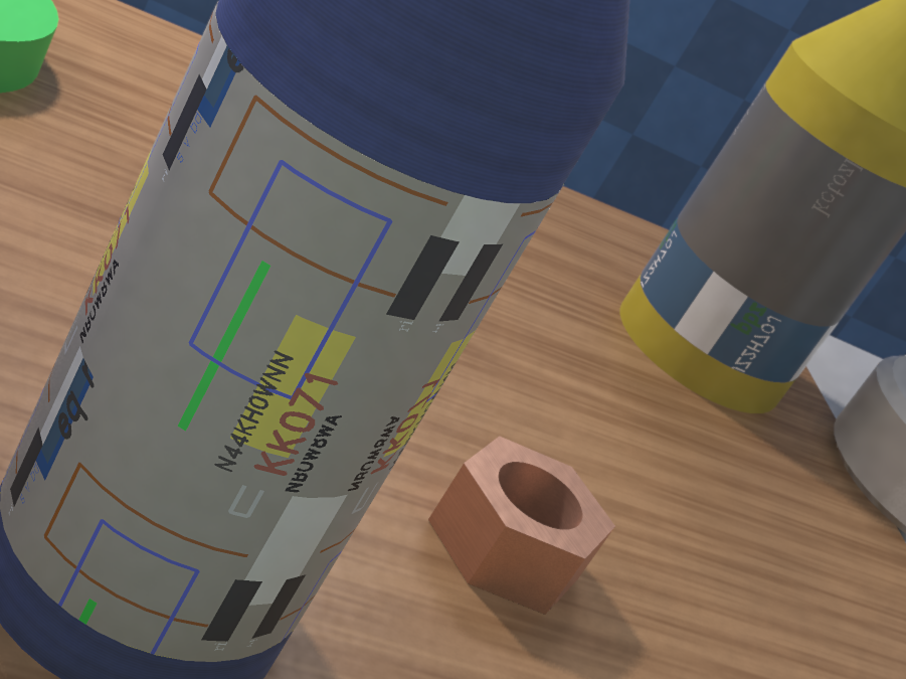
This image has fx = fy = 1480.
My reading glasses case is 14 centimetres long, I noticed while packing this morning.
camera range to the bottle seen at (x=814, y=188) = 49 centimetres.
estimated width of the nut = 4 centimetres.
